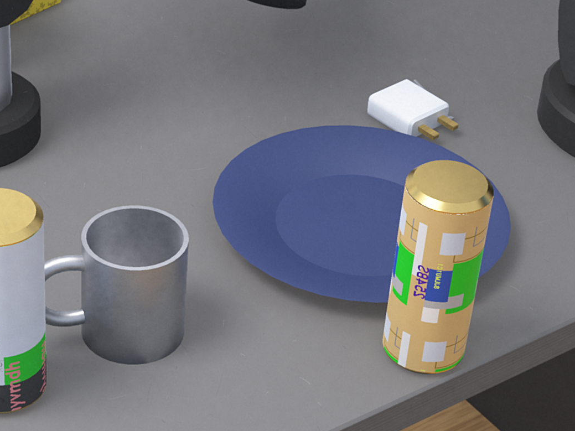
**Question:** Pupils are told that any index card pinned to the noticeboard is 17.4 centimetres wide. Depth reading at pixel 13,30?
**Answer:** 132.4 centimetres

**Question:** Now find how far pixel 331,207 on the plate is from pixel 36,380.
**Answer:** 28.5 centimetres

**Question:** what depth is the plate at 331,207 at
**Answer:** 114.8 centimetres

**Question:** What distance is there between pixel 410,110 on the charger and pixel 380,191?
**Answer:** 9.4 centimetres

